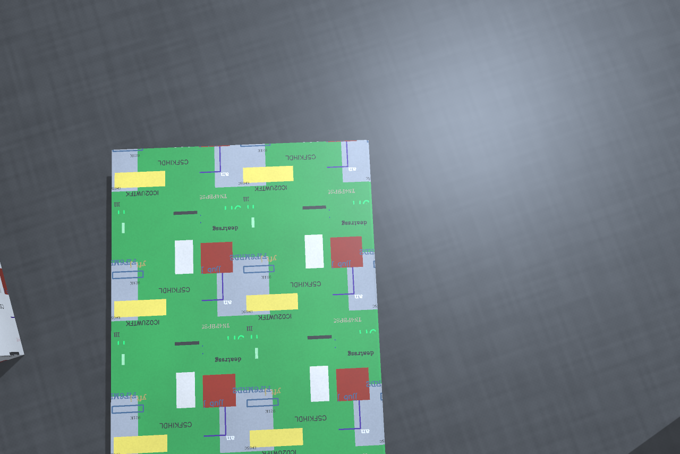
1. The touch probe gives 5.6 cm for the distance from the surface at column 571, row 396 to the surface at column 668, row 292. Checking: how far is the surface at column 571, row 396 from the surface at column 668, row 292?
5.6 cm.
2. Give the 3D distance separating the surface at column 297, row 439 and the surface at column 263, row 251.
About 6.7 cm.
